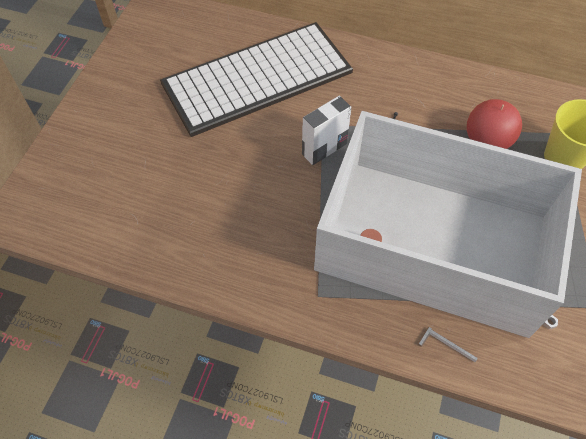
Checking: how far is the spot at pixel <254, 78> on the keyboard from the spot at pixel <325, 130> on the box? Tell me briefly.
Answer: 204 millimeters or so.
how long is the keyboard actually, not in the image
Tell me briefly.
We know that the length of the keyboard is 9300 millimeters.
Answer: It looks closer to 298 millimeters, so I'd double-check that 9300 millimeters.
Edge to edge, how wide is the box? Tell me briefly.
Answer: Around 84 millimeters across.
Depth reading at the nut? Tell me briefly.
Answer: Roughly 816 millimeters from the viewpoint.
